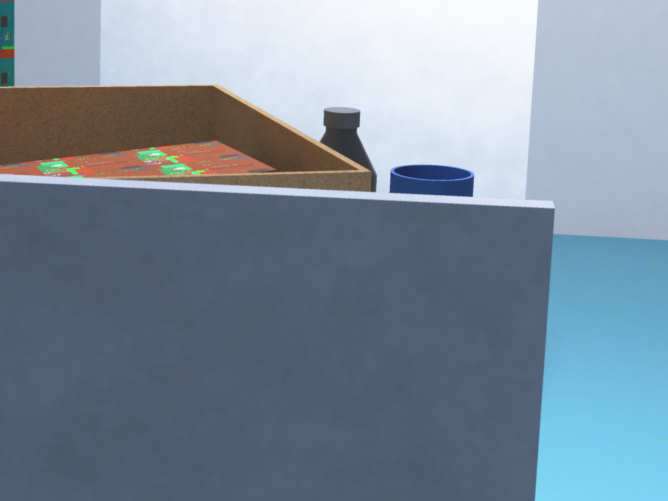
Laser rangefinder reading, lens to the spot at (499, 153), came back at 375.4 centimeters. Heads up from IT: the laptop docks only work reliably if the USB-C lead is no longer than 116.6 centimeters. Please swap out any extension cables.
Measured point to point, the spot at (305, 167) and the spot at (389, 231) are 45.3 centimeters apart.
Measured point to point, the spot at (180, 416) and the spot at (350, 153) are 58.5 centimeters apart.
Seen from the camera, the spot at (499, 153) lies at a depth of 375.4 centimeters.
